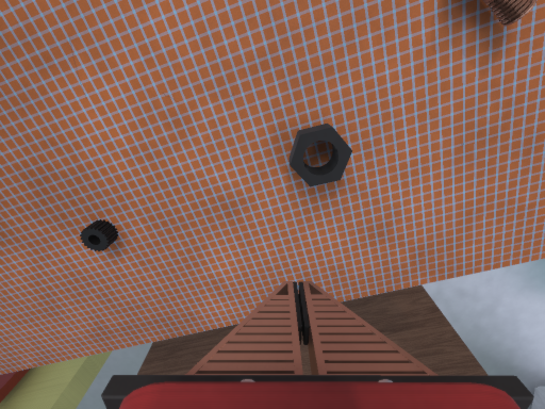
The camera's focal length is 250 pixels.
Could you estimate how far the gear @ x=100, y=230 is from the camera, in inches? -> It's 8.4 inches away.
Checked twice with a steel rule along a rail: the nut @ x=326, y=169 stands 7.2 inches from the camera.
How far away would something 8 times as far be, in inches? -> Going by the figure you gave, it's 57.6 inches.
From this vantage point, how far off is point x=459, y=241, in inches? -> 8.7 inches from the camera.
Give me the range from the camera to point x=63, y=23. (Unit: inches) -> That's 6.2 inches.
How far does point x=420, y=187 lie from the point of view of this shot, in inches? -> Depth: 7.9 inches.
